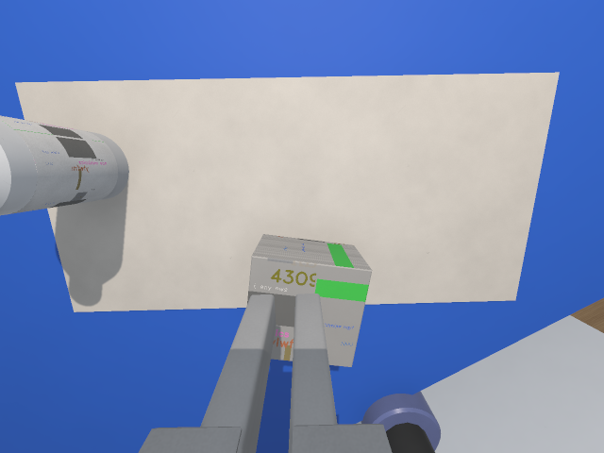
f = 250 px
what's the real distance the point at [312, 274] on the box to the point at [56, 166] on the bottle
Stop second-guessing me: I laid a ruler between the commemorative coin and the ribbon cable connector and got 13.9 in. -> About 7.6 in apart.
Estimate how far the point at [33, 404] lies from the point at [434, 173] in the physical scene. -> They're about 21 in apart.
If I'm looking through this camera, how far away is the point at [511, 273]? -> That's 10.6 in.
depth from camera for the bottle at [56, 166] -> Approximately 6.6 in.
